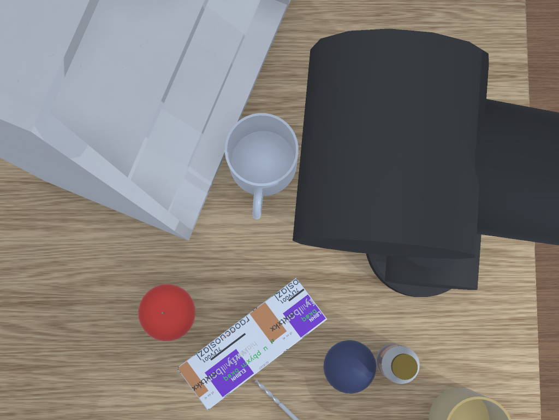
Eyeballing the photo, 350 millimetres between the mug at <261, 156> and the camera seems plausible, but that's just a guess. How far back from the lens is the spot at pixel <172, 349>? 1155 millimetres.
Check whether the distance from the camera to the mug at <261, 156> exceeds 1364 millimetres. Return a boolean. False
